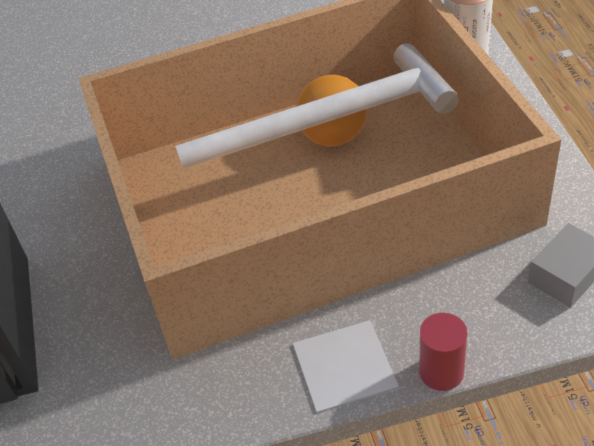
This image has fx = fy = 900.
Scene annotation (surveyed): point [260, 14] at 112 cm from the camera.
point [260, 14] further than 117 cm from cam no
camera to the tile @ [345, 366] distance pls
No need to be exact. 76 cm
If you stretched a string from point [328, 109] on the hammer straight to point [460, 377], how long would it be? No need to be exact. 29 cm
